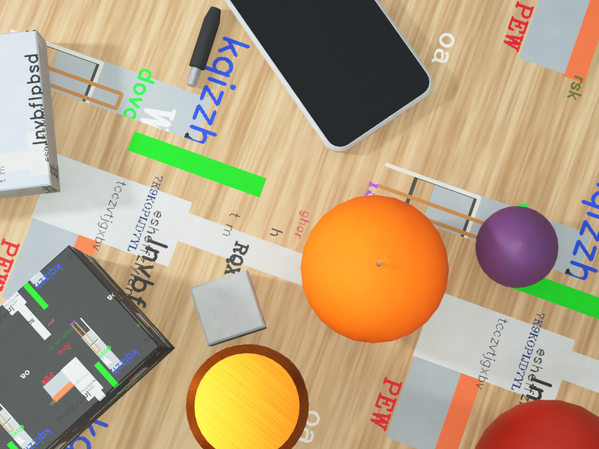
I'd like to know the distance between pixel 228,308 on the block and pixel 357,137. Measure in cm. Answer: 11.7 cm
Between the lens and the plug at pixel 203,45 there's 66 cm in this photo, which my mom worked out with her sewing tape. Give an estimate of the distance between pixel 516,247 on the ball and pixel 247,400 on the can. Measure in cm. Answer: 16.8 cm
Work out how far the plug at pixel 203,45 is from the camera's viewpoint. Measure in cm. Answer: 66 cm
